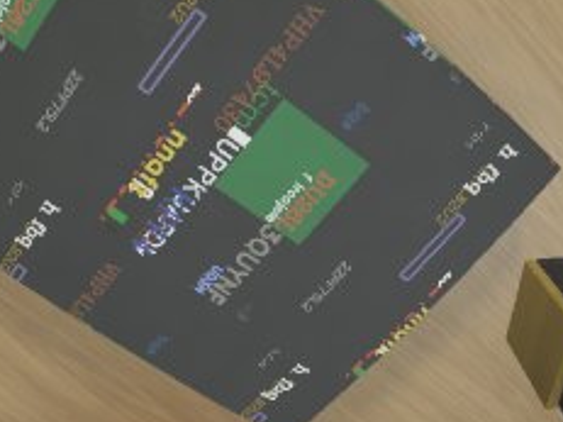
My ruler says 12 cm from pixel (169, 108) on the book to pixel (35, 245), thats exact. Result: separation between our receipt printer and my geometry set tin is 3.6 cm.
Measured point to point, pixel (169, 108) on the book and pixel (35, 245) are 12 cm apart.
